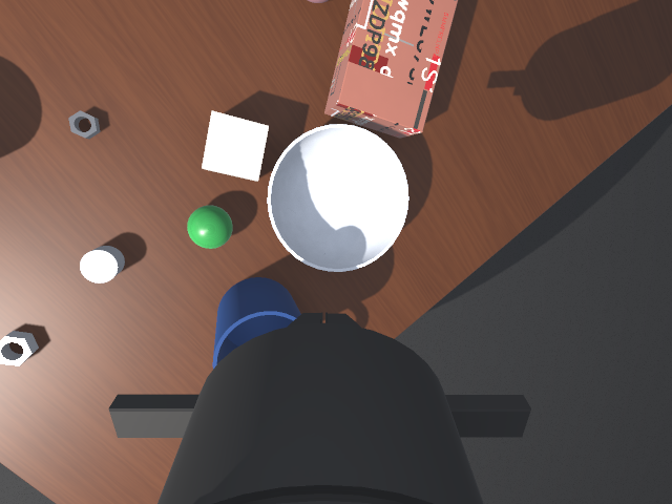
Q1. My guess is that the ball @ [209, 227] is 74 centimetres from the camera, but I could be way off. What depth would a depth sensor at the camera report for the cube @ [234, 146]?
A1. 33 centimetres

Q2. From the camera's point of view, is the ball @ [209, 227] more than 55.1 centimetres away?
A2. no

